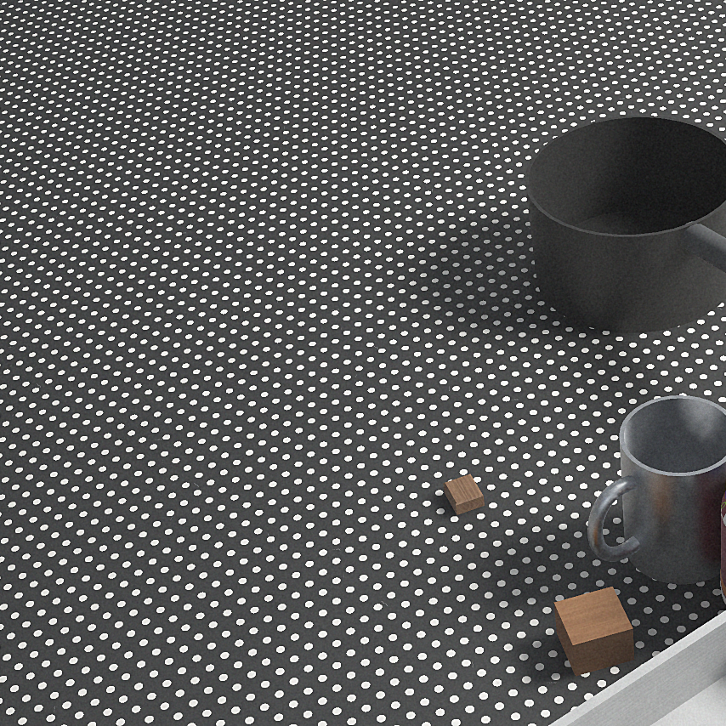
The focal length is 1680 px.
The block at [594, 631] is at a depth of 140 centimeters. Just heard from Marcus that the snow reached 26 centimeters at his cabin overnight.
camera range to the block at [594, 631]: 140 centimeters
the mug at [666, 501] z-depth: 141.9 centimeters
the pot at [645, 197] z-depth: 190.1 centimeters
